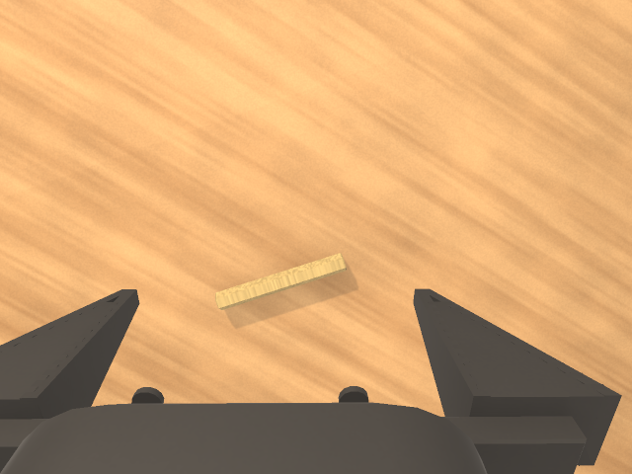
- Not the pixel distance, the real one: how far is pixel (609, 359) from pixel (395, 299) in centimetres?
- 10.1 cm
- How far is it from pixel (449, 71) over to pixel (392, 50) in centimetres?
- 2.5 cm
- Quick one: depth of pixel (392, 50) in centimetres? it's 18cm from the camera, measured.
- 18 cm
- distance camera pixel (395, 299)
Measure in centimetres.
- 19.4 cm
